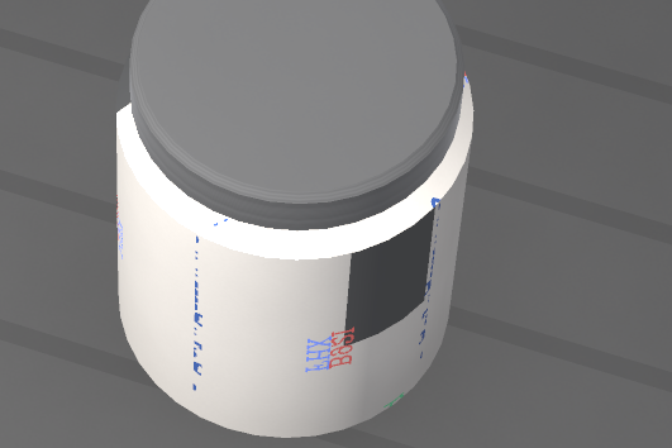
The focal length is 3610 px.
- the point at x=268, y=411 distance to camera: 87.7cm
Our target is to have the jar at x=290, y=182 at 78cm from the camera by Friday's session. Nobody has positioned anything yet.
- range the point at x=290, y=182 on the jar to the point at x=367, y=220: 2.4cm
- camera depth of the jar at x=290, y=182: 80.6cm
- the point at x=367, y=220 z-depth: 82cm
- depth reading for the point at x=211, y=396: 87.8cm
